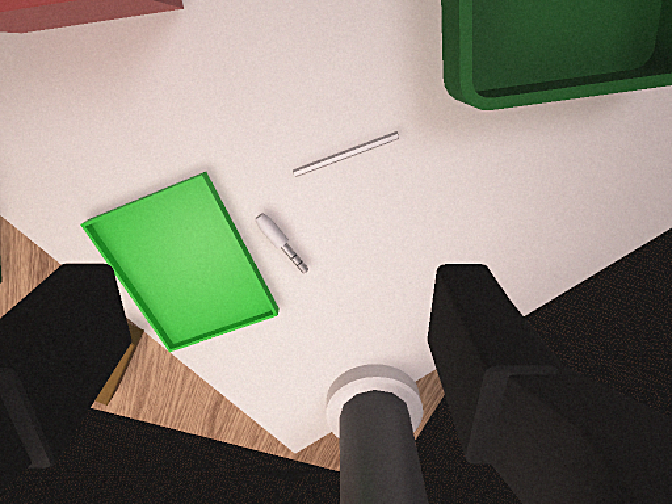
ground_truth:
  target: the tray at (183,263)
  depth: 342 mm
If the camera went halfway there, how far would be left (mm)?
171 mm

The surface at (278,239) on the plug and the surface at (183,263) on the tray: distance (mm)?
around 83 mm

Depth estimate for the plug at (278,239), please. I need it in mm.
around 324 mm

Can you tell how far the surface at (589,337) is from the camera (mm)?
around 1429 mm

